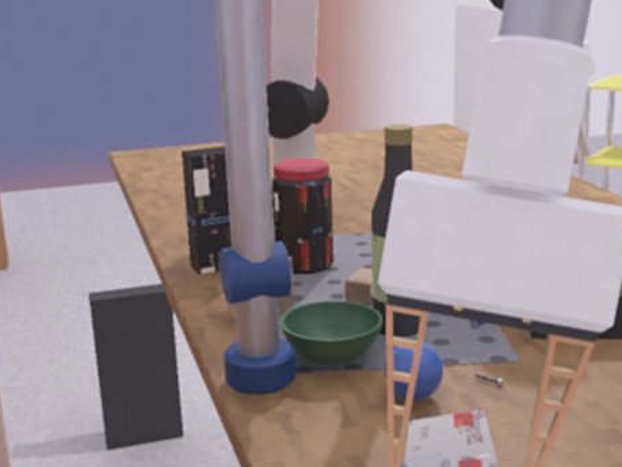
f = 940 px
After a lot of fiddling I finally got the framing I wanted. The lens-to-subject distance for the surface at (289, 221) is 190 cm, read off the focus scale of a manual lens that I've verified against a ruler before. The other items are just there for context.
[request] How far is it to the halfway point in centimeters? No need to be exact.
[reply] Going by the figure you gave, it's 95 cm.
